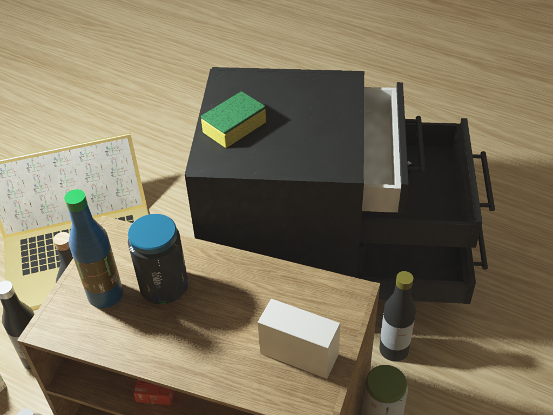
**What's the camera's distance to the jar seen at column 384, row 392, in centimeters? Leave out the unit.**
129.3

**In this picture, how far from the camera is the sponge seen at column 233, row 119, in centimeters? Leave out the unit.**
130.6

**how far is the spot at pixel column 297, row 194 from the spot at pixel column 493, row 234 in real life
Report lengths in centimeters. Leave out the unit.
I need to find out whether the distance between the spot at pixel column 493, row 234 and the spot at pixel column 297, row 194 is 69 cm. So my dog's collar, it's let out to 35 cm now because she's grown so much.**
65.5

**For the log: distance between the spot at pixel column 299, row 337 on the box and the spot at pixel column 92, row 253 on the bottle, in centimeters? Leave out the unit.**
33.8

